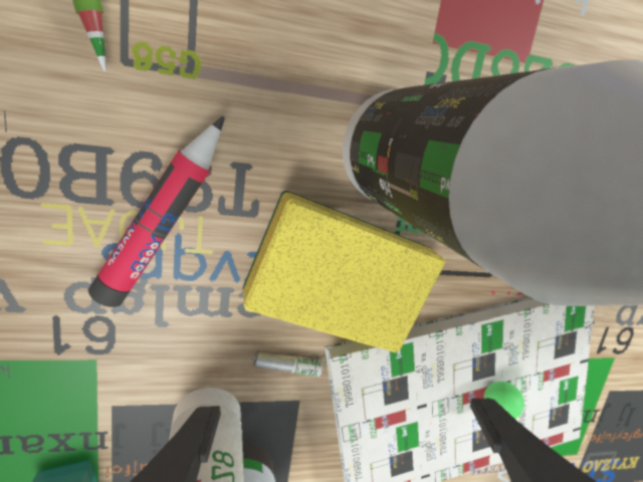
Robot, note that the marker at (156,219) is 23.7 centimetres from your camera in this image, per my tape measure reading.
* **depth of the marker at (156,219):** 23.7 centimetres
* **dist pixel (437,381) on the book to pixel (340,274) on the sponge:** 14.1 centimetres
